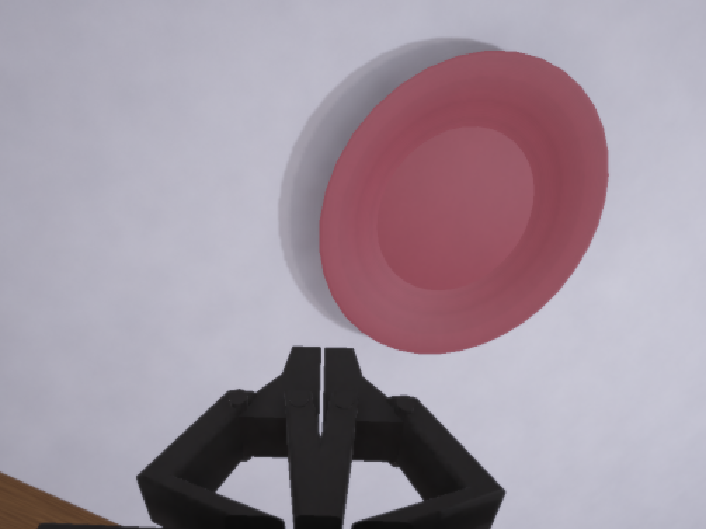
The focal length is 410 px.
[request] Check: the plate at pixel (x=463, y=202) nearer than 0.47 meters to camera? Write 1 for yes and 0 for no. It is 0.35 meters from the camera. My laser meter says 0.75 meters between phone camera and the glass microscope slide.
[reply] 1
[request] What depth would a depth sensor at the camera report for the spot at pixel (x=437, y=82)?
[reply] 0.28 meters
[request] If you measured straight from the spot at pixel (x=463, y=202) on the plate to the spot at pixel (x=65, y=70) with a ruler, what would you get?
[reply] 0.298 meters
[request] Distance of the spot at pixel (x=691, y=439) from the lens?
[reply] 0.646 meters
